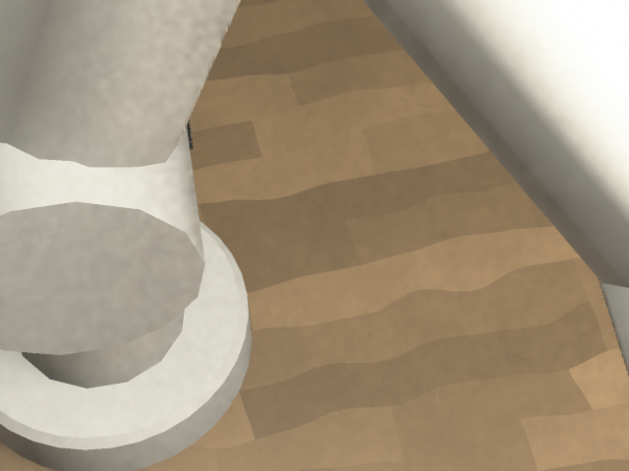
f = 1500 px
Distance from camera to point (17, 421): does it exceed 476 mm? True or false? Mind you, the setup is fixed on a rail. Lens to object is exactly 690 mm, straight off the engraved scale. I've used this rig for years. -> true
